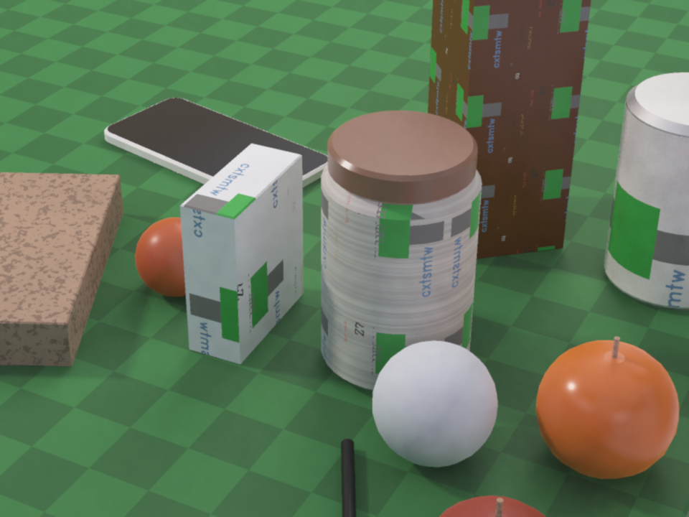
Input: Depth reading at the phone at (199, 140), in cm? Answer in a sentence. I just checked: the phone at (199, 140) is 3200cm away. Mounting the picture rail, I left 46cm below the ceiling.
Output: 3200cm can't be right. It looks like about 86.3cm.
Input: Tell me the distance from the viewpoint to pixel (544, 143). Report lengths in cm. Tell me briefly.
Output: About 72.7cm.
